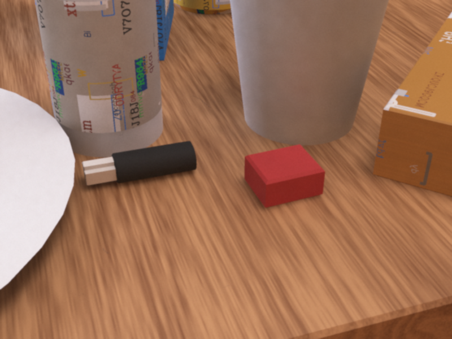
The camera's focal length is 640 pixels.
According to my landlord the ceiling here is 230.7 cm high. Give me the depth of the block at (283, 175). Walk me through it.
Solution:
True size ≈ 3.7 cm
Opposite edges: (247, 183), (321, 167)
Size in the image = √((321 - 247)² + (183 - 167)²) = 76 px
Depth = focal length × true size / size in the image = 640 × 3.7 / 76 = 31.2 cm
